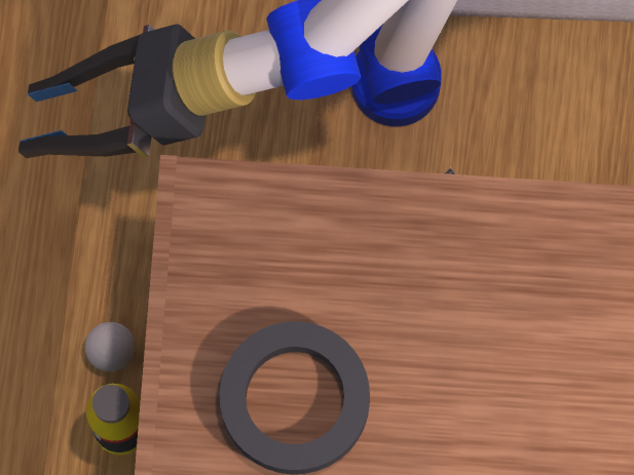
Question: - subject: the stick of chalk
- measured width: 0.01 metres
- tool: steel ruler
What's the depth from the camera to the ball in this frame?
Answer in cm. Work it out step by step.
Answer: True span ≈ 4.2 cm
Edge pixels: (85, 347), (135, 347)
Apparent span = 135 - 85 = 50 px
Focal length ≈ 3360 px
Depth = focal length · true span / apparent span = 3360 · 4.2 / 50 = 282.2 cm
